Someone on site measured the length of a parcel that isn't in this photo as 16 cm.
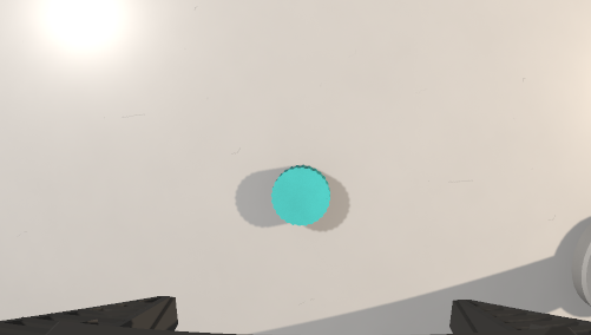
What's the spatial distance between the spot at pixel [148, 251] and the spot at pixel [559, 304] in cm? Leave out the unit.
33.9
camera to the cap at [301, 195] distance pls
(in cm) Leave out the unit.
32.4
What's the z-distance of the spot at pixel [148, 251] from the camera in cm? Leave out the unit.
35.5
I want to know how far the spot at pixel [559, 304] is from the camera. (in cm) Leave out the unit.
34.1
